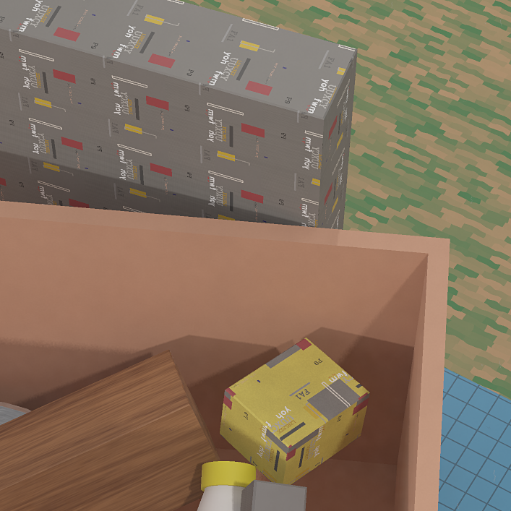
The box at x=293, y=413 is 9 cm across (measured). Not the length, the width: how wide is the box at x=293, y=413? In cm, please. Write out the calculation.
Real size = 9.0 cm, as given
No estimate is needed, so the answer is 9.0 cm.
